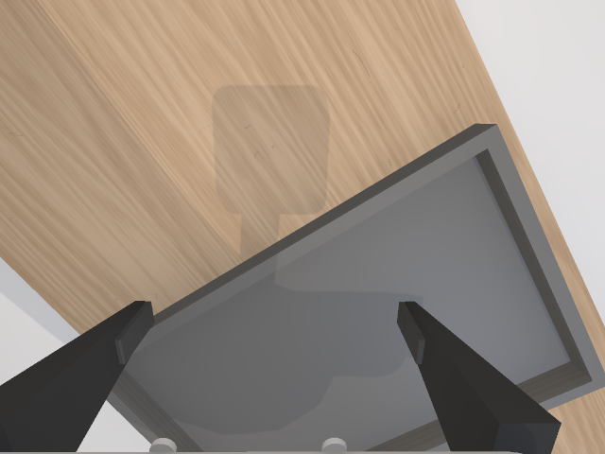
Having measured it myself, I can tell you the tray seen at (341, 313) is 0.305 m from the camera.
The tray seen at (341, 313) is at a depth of 0.305 m.
